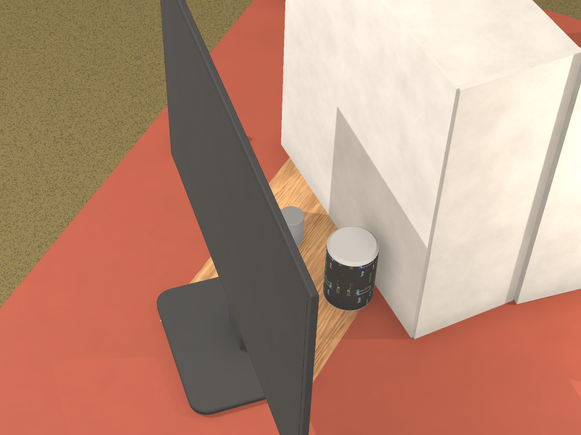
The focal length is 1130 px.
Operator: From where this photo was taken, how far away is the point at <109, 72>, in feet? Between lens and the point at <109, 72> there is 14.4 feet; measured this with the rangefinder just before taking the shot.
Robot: 14.4 feet
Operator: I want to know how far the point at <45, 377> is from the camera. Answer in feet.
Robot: 6.9 feet
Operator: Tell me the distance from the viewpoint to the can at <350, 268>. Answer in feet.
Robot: 7 feet
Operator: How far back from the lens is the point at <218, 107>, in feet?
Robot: 5.7 feet
